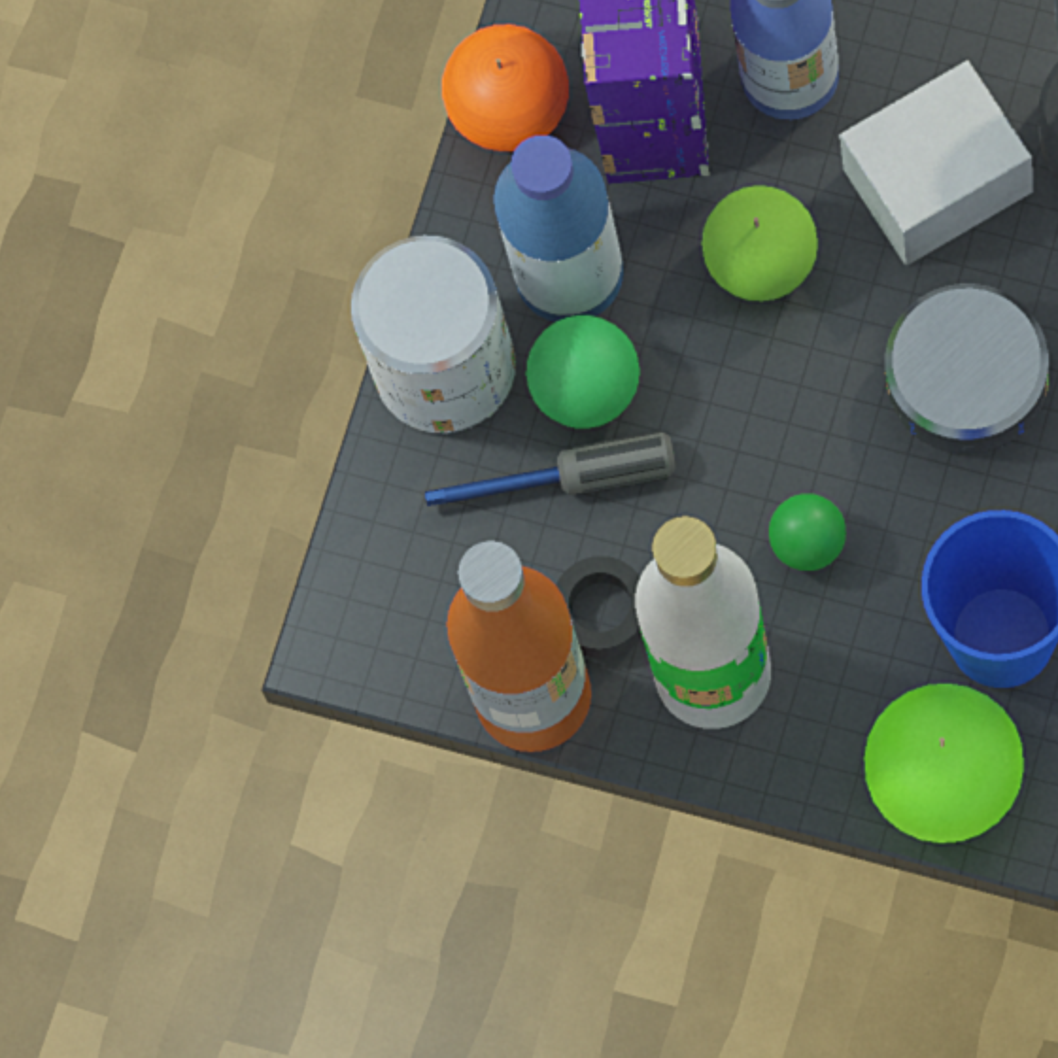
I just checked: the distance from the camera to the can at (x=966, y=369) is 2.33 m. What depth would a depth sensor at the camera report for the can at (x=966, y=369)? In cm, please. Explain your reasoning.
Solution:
Distance ≈ 233.0 cm (your figure)
No estimate is needed, so the answer is 233.0 cm.
